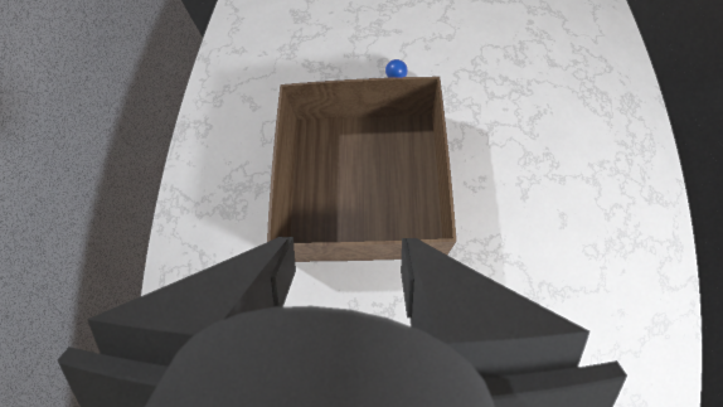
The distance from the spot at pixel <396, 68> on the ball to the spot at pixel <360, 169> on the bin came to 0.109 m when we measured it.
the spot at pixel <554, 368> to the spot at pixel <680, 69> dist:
1.545 m
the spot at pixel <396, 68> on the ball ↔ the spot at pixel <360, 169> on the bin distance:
0.109 m
